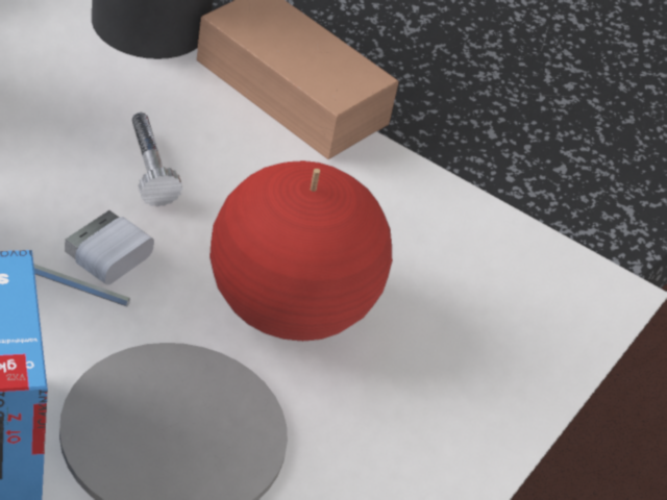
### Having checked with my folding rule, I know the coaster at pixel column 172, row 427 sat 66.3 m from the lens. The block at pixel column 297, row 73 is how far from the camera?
79.3 cm

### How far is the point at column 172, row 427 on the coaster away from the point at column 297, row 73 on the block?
20.7 cm

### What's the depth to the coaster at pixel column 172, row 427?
It looks closer to 66.3 cm, so I'd double-check that 66.3 m.

